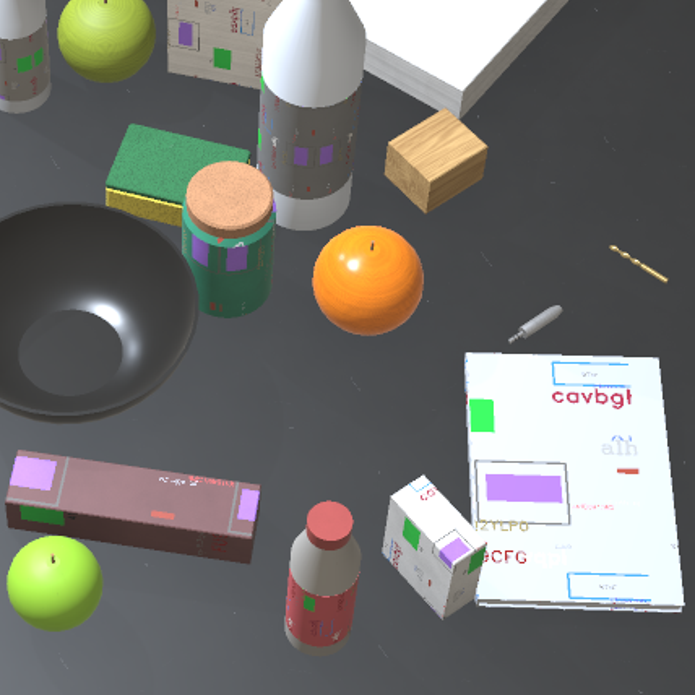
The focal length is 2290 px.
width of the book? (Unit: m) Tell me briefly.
It's about 0.15 metres across.
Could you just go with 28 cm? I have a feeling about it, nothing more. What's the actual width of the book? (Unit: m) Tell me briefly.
It measures about 0.15 metres.
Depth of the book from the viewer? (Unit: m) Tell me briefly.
1.67 metres from the camera.
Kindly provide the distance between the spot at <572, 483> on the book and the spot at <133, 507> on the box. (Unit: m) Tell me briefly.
approx 0.32 metres
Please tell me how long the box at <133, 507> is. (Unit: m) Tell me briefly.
close to 0.18 metres
